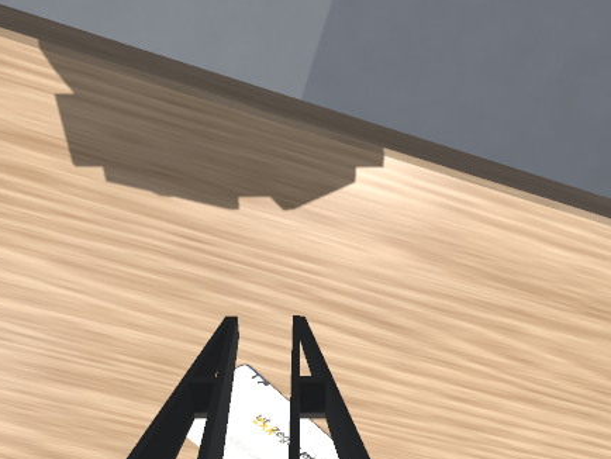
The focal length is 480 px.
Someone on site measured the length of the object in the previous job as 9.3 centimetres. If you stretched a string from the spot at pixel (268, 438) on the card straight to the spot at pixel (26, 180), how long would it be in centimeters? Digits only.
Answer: 15.2
